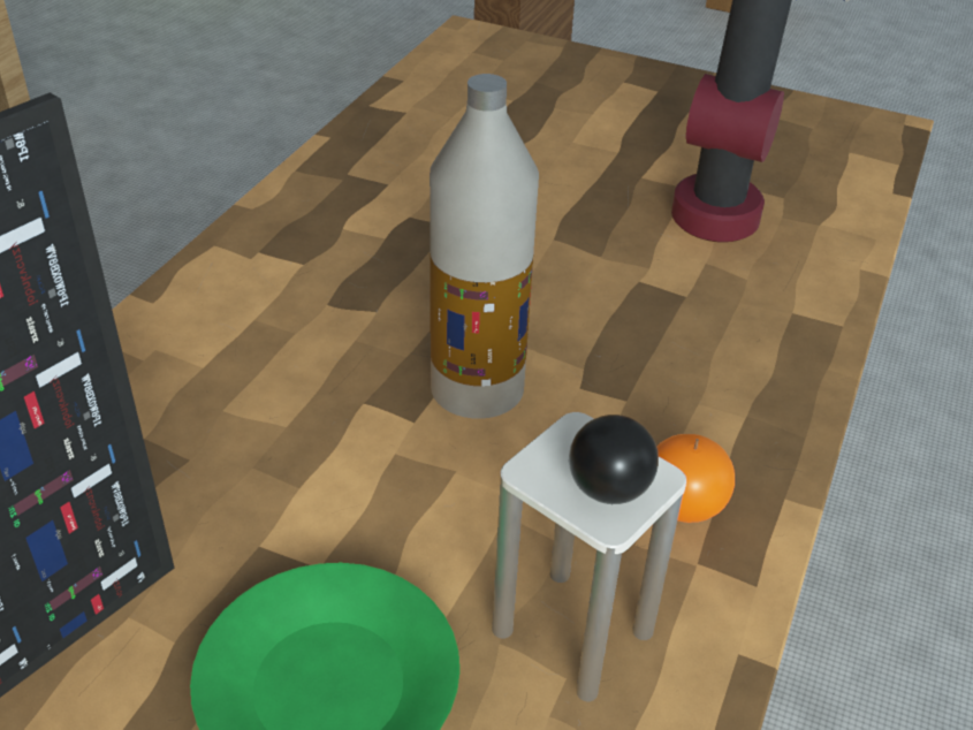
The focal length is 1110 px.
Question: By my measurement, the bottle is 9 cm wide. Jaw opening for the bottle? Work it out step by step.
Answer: True span ≈ 9.0 cm, as given
So the width is 9.0 cm.
